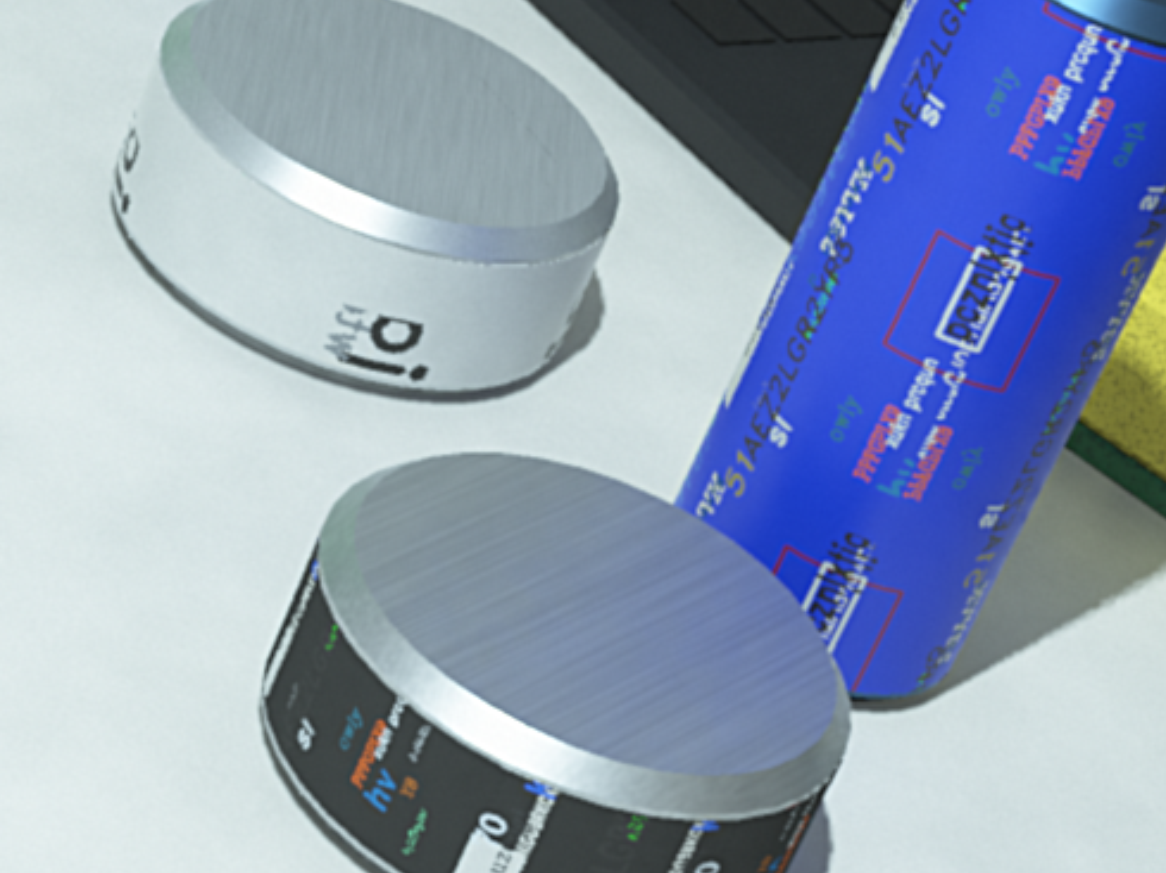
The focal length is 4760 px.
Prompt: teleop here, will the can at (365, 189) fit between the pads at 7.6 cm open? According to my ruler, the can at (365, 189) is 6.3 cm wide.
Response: yes

